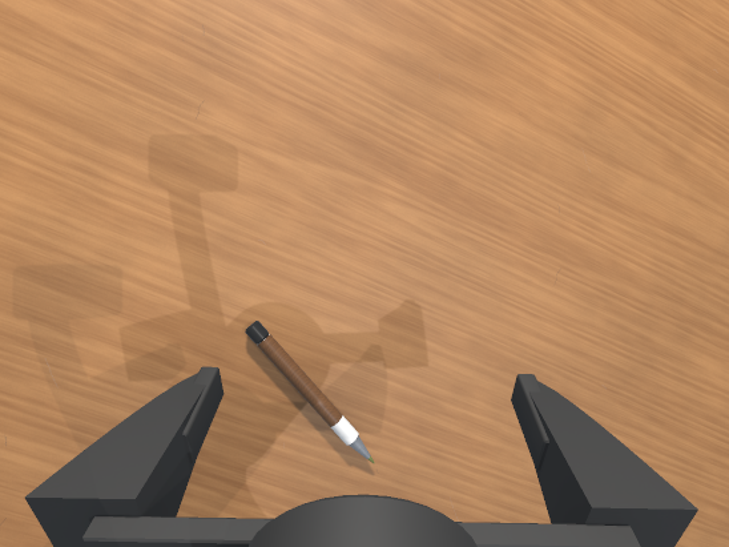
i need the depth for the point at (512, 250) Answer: 10.5 in.
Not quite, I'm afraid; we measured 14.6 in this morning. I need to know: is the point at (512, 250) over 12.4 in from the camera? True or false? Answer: True.
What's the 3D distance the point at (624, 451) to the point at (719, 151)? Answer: 15.4 in.
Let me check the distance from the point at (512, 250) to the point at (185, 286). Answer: 10.6 in.
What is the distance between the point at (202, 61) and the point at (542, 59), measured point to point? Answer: 11.3 in.
